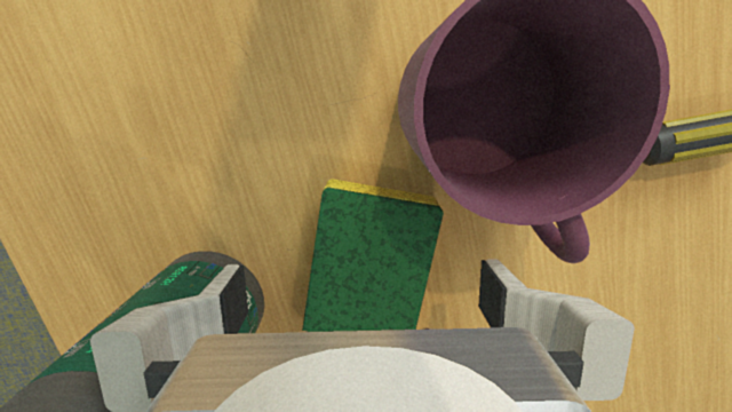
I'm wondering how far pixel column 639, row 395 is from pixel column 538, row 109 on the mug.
209 mm
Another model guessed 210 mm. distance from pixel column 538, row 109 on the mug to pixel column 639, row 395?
209 mm
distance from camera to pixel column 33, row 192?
230 mm
